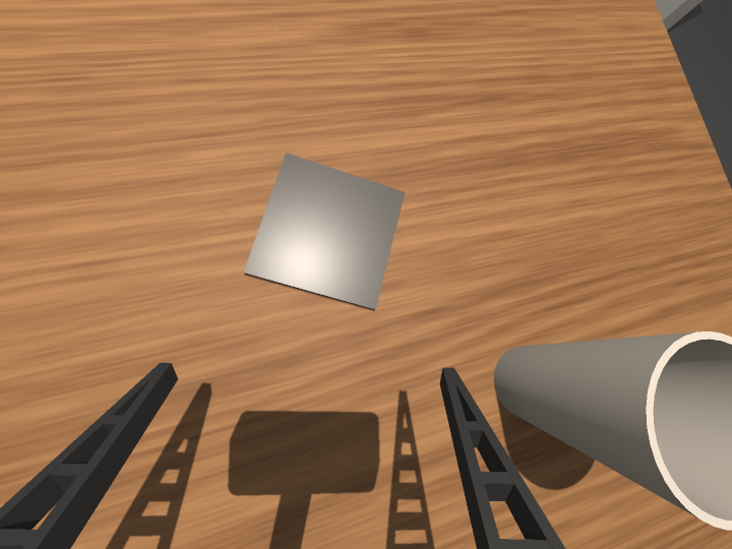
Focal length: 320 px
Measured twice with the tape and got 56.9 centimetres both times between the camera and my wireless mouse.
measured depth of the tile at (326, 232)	21 centimetres
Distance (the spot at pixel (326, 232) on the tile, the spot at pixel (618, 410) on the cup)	17.1 centimetres
